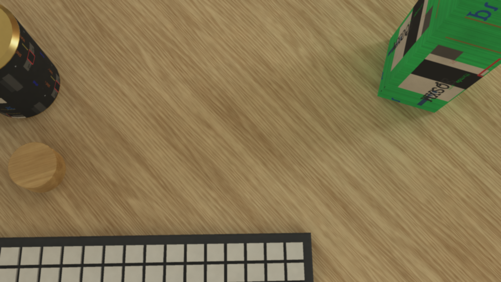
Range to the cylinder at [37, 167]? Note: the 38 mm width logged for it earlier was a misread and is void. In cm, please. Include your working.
Real size ~ 5.1 cm
Endpoints: (12, 155), (62, 180)
Apparent size = sqrt((62 - 12)**2 + (180 - 155)**2) = 56 px
Focal length ~ 460 px
Depth = focal length * real size / apparent size = 460 * 5.1 / 56 = 41.9 cm
